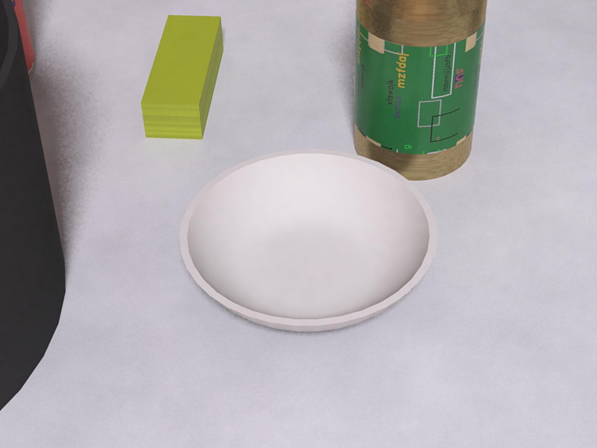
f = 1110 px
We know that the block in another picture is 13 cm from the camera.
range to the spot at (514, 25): 58 cm
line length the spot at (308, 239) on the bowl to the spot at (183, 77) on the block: 11 cm
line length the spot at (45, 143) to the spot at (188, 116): 7 cm
